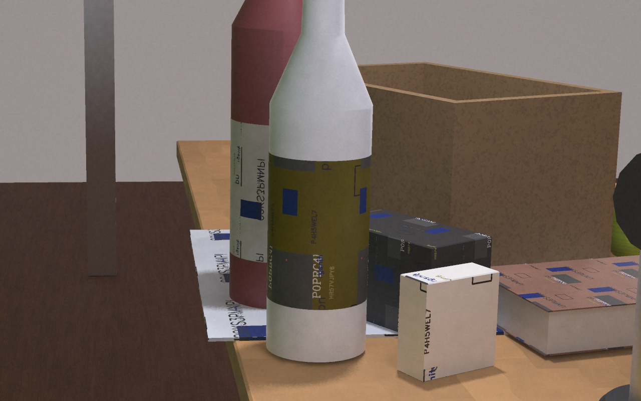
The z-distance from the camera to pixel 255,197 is 105 cm.
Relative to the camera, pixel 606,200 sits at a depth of 120 cm.
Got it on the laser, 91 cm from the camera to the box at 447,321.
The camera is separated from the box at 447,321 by 91 cm.
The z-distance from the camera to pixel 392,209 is 118 cm.
